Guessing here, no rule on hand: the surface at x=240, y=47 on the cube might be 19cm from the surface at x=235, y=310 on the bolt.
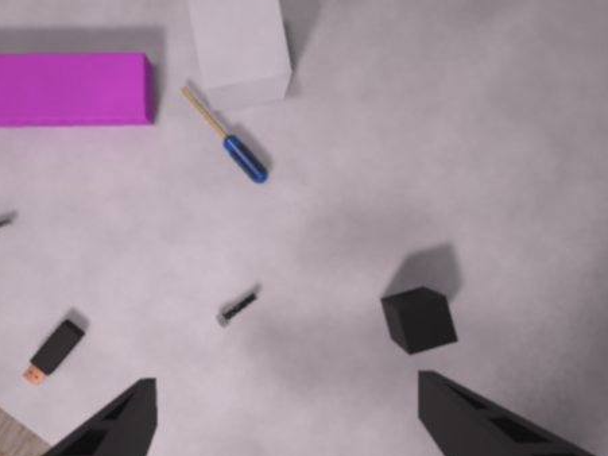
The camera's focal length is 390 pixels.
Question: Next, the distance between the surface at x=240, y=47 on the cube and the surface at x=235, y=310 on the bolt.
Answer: Roughly 17.2cm.

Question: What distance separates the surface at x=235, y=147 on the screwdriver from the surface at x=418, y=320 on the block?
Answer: 16.6cm

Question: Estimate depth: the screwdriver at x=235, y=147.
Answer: That's 26.6cm.

